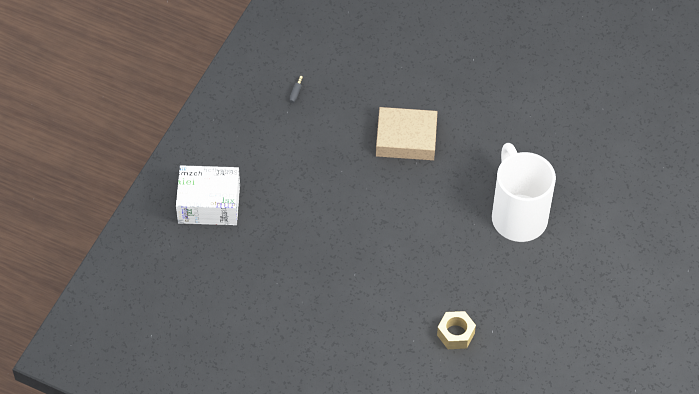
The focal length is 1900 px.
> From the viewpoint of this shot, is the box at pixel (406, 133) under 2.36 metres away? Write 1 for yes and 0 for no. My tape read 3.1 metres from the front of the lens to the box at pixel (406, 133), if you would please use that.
0
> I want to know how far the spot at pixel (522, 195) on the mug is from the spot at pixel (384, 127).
about 0.25 metres
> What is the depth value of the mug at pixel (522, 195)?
about 3.07 metres
